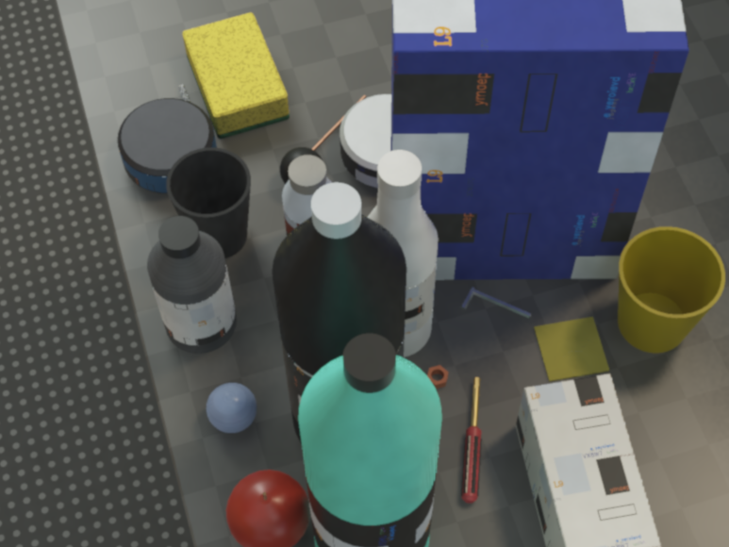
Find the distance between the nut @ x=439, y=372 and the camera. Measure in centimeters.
106

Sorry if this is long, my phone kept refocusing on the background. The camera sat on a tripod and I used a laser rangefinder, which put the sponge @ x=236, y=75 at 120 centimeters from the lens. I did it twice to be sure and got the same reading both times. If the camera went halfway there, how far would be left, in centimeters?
60

